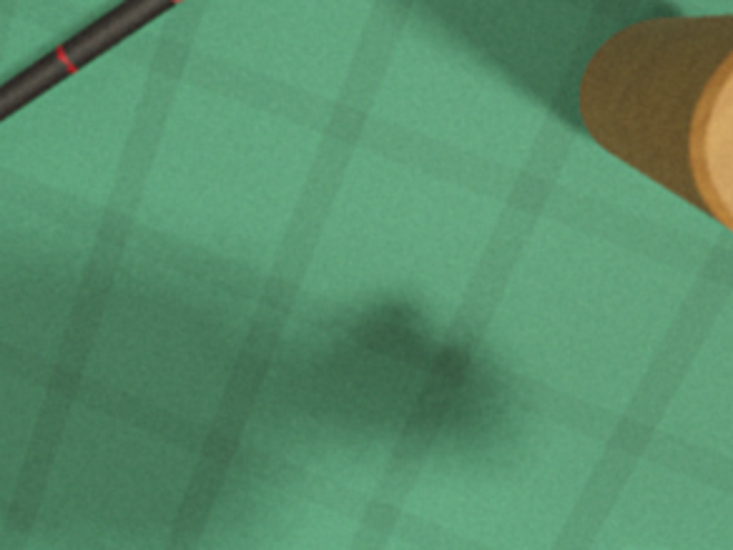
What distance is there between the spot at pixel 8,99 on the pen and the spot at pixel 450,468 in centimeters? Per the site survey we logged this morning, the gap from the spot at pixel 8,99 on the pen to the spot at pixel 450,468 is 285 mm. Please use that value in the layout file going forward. It comes to 28.5 cm.
